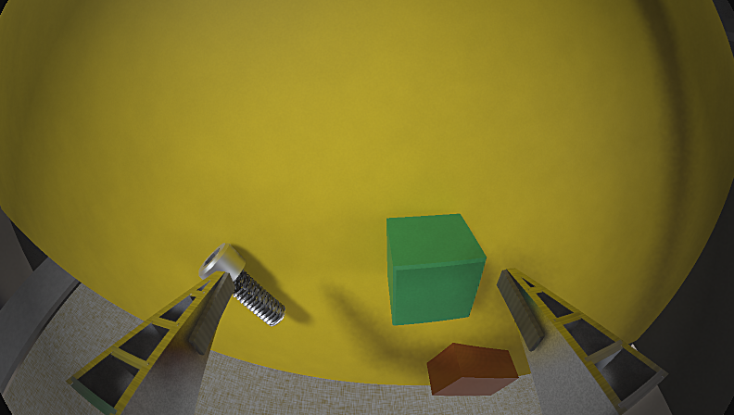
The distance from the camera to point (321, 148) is 10.4cm.
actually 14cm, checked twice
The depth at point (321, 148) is 14cm.
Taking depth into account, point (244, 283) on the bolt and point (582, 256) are 29.7cm apart.
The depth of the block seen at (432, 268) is 11.9cm.
